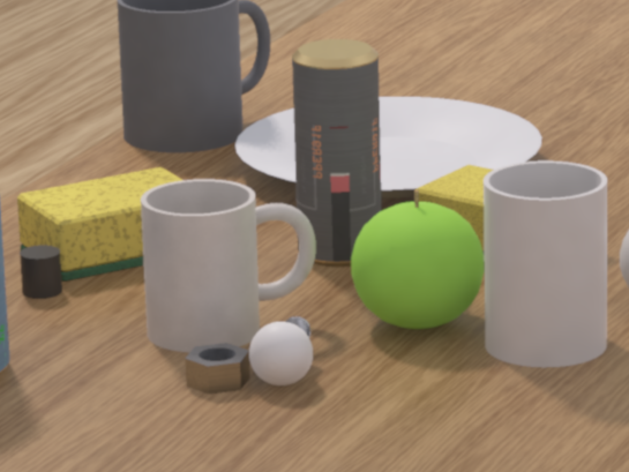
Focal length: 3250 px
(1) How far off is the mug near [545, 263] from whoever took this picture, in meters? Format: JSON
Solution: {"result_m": 1.8}
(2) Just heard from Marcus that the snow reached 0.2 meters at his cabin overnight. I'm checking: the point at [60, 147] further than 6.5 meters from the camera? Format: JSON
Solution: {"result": false}
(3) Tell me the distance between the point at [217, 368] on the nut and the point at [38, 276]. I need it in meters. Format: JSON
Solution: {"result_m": 0.2}
